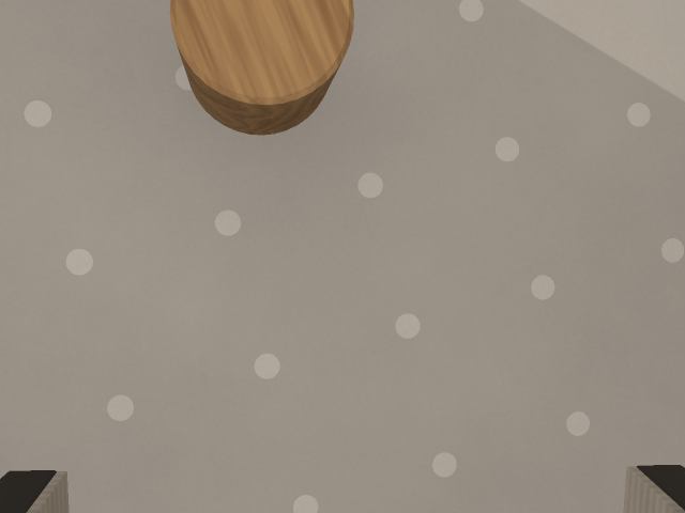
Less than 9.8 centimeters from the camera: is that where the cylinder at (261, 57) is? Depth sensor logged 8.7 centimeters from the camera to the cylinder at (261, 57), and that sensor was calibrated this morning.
Yes.
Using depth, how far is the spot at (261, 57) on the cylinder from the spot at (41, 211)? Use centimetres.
I get 4.6 centimeters.
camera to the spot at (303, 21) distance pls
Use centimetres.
It's 8.8 centimeters away.
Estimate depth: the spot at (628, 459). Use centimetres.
The depth is 12.1 centimeters.
